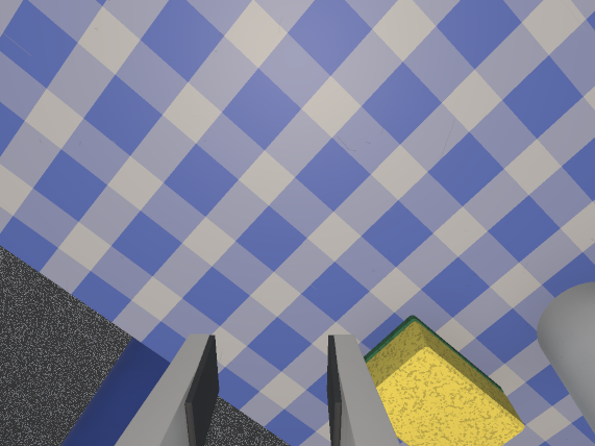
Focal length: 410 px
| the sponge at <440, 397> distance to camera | 9 in. |
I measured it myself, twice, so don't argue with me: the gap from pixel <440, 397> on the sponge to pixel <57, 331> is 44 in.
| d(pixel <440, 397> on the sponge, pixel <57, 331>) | 44 in. |
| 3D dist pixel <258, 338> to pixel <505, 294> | 6 in. |
